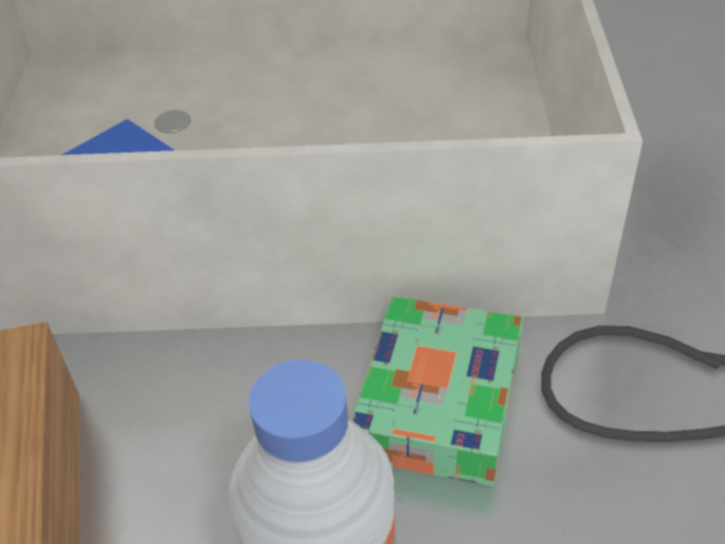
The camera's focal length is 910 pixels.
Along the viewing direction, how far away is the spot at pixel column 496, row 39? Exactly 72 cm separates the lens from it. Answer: 72 cm.
